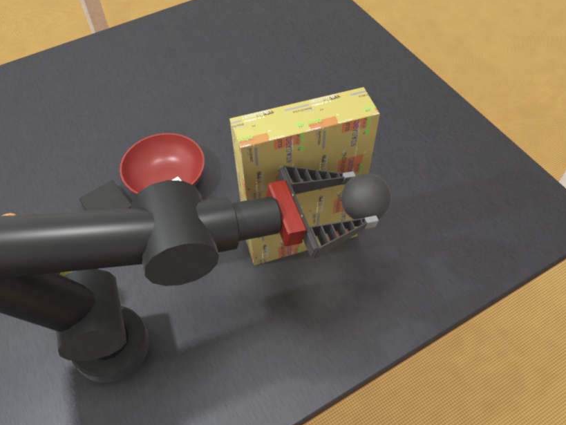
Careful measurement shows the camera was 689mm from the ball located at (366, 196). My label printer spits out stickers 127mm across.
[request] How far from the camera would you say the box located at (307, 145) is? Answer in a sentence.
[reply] The distance between the lens and the box located at (307, 145) is 703mm.
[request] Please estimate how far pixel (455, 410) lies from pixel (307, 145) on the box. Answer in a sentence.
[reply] Taking depth into account, pixel (307, 145) on the box and pixel (455, 410) are 1254mm apart.
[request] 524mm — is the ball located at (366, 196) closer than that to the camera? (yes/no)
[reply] No.
